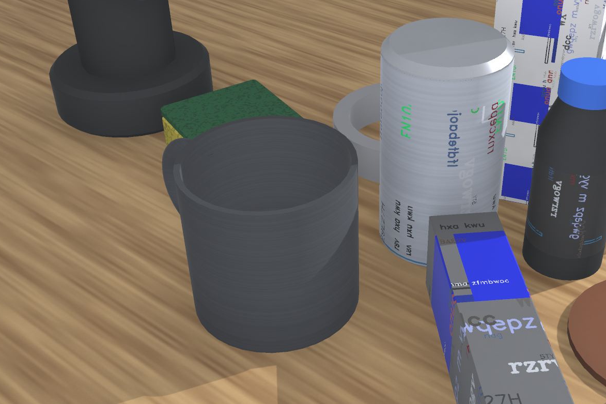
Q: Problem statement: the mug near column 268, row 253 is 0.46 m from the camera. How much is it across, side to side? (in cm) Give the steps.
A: Distance ≈ 46.0 cm (as stated)
Edges: (186, 254), (358, 212)
Apparent size = √((358 − 186)² + (254 − 212)²) = 177 px
Focal length ≈ 840 px
True size = distance × apparent size / focal length = 46.0 × 177 / 840 = 9.7 cm
